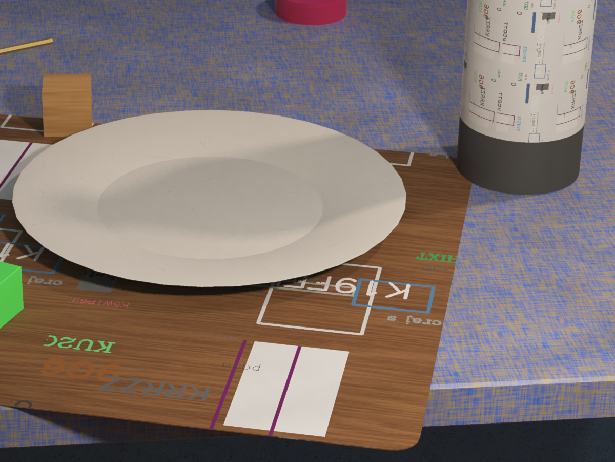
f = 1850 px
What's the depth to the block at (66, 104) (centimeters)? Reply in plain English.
Depth: 134.2 centimetres.
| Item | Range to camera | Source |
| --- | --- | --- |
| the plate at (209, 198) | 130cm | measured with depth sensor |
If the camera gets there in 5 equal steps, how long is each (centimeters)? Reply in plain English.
It works out to 26 centimetres.
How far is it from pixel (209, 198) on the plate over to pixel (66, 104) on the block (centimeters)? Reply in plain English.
Straight line: 15.6 centimetres.
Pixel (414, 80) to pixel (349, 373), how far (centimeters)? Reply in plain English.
It comes to 45.4 centimetres.
